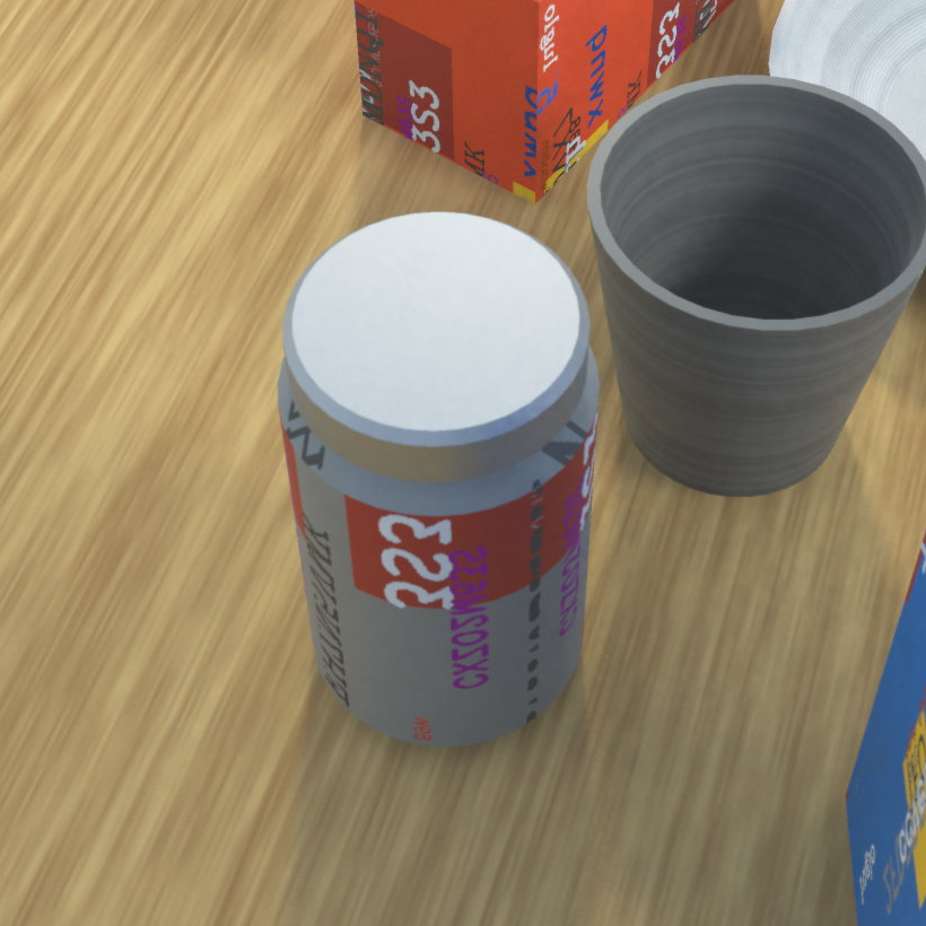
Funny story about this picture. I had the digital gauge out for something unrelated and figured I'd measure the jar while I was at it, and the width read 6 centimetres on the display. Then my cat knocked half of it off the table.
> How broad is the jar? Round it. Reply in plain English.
The answer is 6 centimetres.
